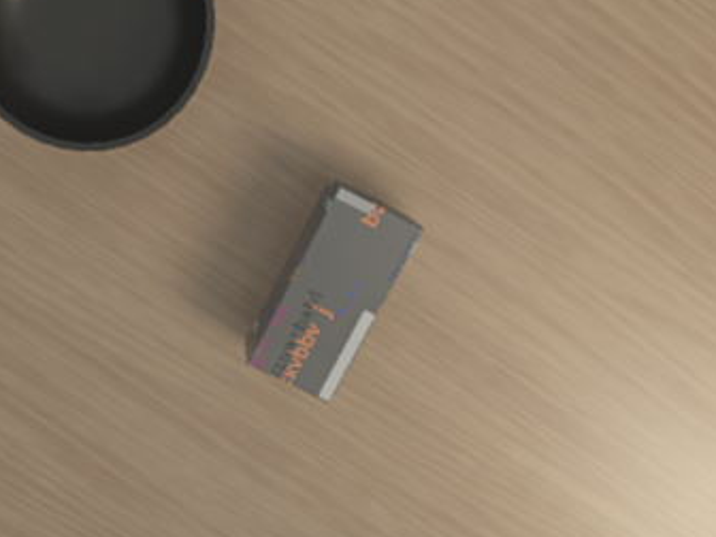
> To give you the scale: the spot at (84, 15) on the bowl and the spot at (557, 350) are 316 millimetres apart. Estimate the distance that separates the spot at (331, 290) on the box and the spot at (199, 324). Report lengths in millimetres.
87 millimetres
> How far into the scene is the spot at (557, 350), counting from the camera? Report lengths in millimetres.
636 millimetres
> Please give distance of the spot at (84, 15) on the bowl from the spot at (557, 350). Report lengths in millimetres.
316 millimetres
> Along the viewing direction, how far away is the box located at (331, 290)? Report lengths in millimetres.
566 millimetres
